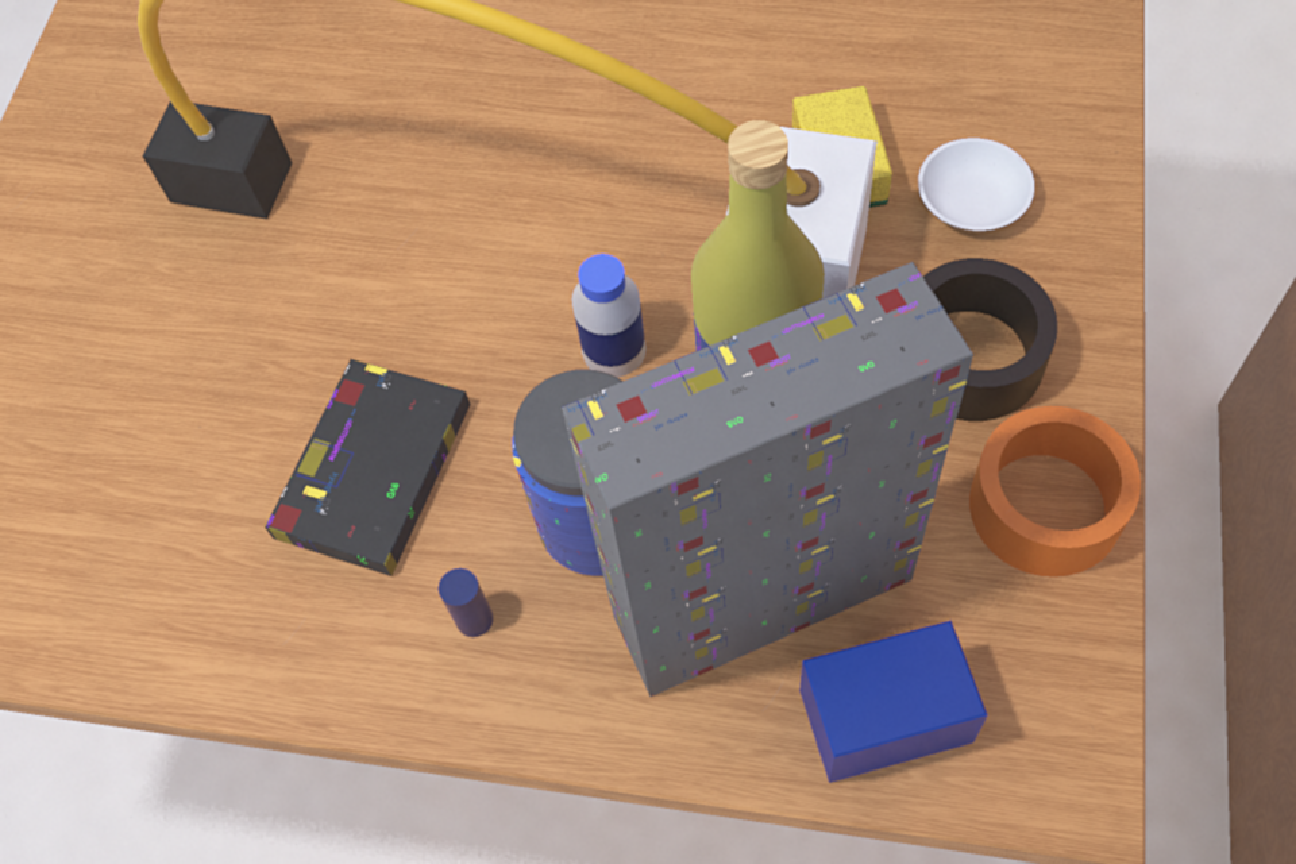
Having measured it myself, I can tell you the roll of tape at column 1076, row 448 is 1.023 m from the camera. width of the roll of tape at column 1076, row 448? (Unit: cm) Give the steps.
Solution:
Depth = 102.3 cm (from the question)
Opposite edges: (981, 455), (1124, 526)
Span in pixels = √((1124 − 981)² + (526 − 455)²) = 160 px
Focal length ≈ 1400 px
Physical span = depth × span in pixels ÷ focal length = 102.3 × 160 ÷ 1400 = 11.7 cm
